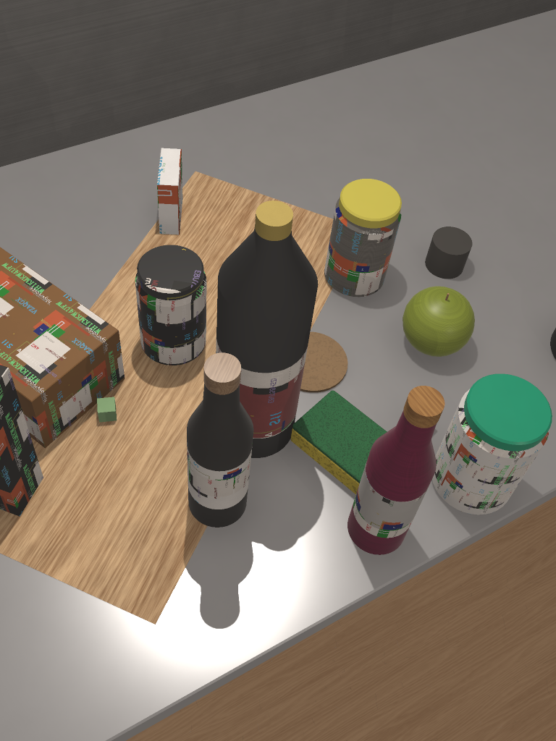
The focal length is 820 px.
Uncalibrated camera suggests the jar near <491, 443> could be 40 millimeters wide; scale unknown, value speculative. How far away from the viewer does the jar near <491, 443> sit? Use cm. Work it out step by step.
Actual span ≈ 8.4 cm
Edge pixels: (452, 421), (529, 467)
Span in the image = √((529 - 452)² + (467 - 421)²) = 90 px
Distance from the camera = focal length · actual span / span in the image = 820 · 8.4 / 90 = 76.5 cm
